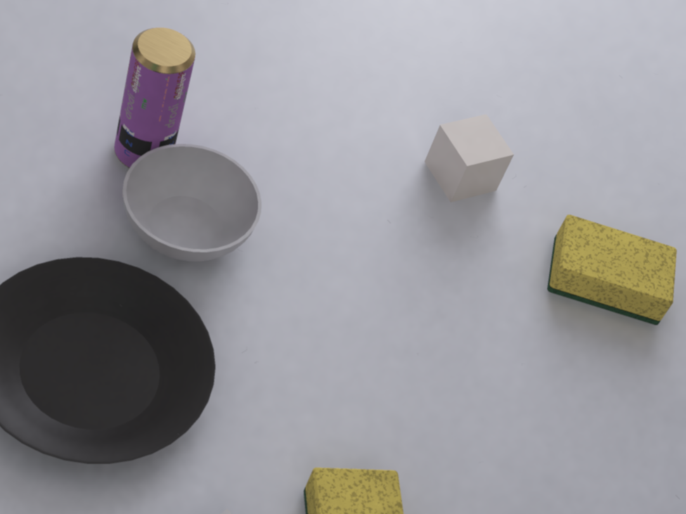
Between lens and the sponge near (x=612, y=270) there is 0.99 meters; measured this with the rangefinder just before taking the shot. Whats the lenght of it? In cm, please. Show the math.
Depth ~ 99.0 cm (from the question)
Edge pixels: (552, 251), (673, 288)
Size in the image = sqrt((673 - 552)**2 + (288 - 251)**2) = 127 px
Focal length ~ 1540 px
Physical size = depth * size in the image / focal length = 99.0 * 127 / 1540 = 8.2 cm
